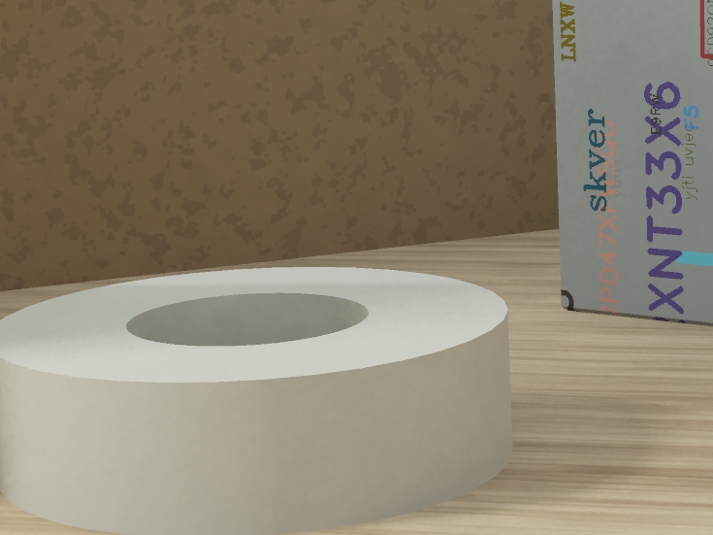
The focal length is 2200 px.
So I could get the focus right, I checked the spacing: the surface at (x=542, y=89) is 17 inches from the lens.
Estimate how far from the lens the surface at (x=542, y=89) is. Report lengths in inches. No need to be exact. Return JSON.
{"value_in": 17}

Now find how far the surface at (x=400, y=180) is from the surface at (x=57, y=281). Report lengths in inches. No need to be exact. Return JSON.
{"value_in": 3}

